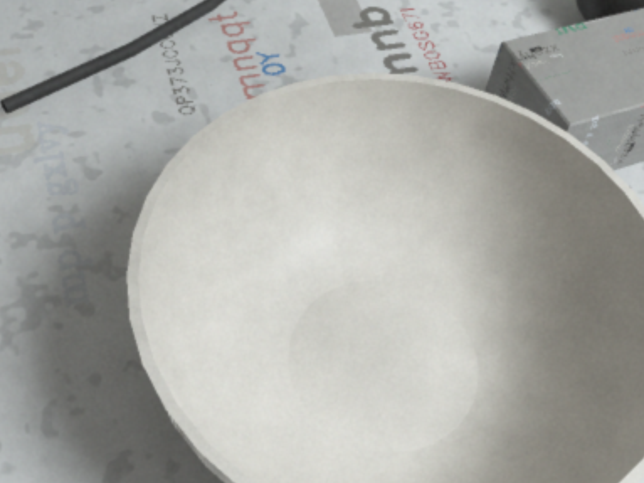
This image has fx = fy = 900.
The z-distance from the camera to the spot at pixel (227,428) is 0.256 meters.
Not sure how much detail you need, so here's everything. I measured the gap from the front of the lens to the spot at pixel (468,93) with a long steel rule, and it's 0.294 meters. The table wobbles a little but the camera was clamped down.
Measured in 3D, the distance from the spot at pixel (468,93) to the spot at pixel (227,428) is 0.132 meters.
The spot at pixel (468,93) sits 0.294 meters from the camera.
